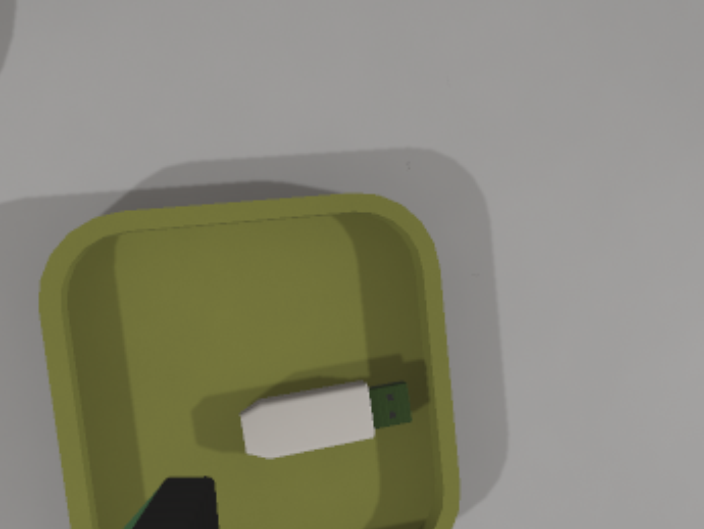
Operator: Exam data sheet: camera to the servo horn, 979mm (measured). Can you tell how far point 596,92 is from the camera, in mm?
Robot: 234
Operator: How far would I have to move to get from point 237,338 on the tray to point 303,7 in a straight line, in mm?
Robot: 97
